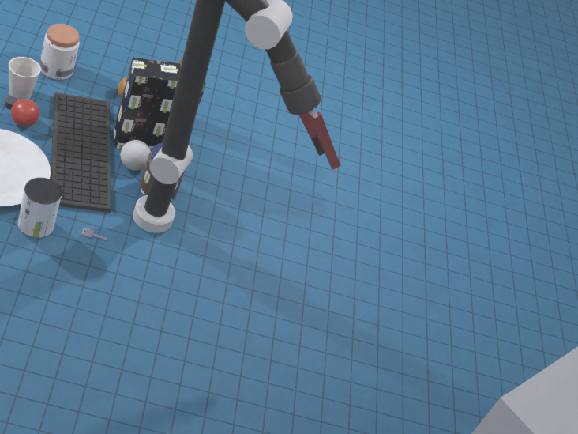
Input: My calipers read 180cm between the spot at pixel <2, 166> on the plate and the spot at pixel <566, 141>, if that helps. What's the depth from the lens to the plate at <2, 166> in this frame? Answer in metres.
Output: 2.48 metres
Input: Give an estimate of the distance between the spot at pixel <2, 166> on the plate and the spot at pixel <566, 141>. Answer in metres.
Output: 1.8 metres
